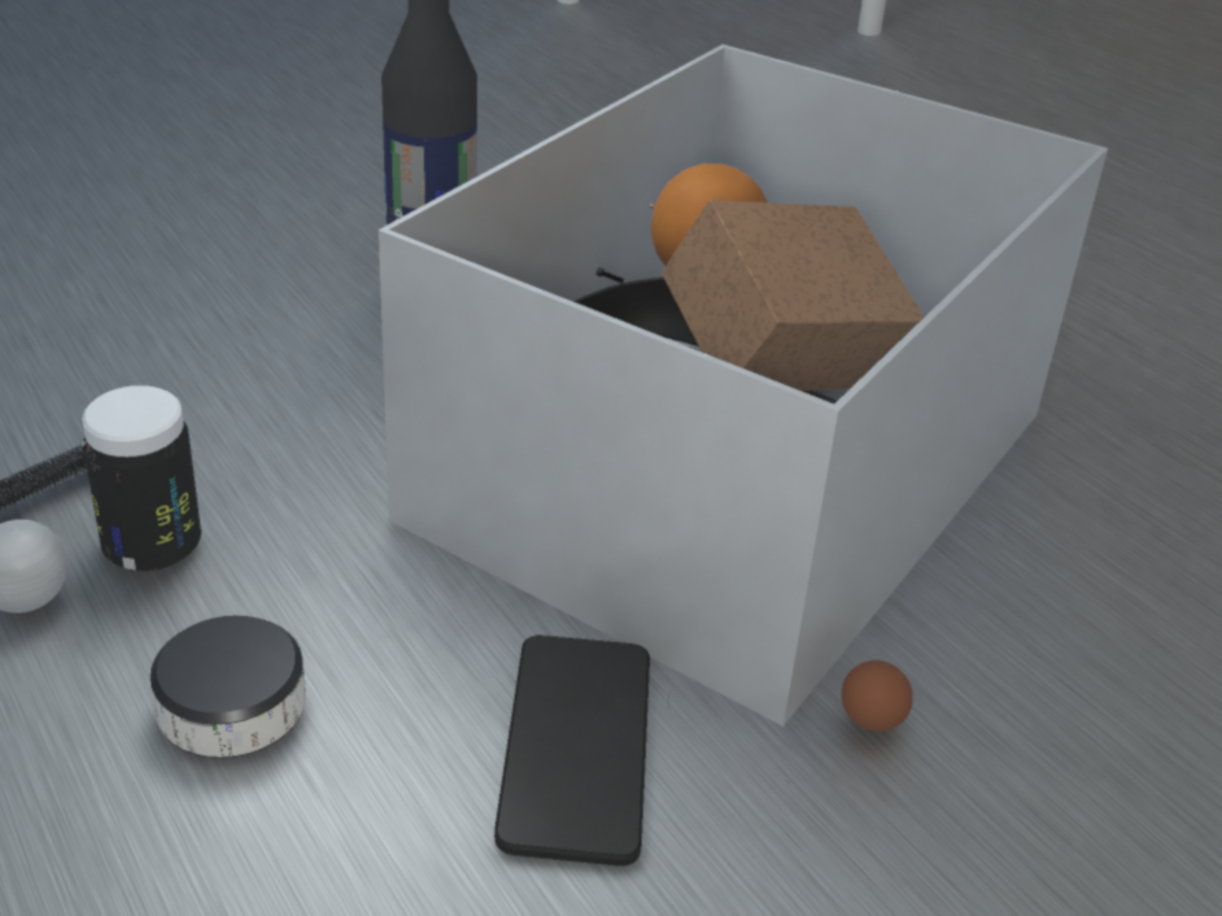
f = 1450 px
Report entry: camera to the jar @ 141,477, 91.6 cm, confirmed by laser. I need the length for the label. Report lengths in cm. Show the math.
Depth = 91.6 cm (your figure)
Edges: (128, 386), (152, 570)
Span in pixels = sqrt((152 - 128)**2 + (570 - 386)**2) = 186 px
Actual span = depth * span in pixels / focal length = 91.6 * 186 / 1450 = 11.8 cm
